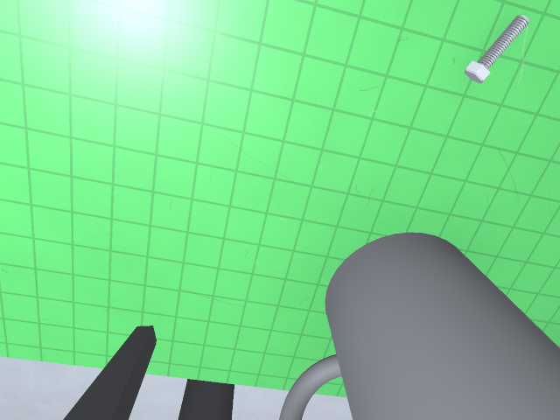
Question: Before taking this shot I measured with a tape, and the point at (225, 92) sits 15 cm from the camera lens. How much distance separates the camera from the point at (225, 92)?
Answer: 15 cm.

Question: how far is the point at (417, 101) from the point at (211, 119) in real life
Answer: 9.5 cm.

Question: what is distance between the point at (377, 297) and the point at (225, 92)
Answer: 11.3 cm.

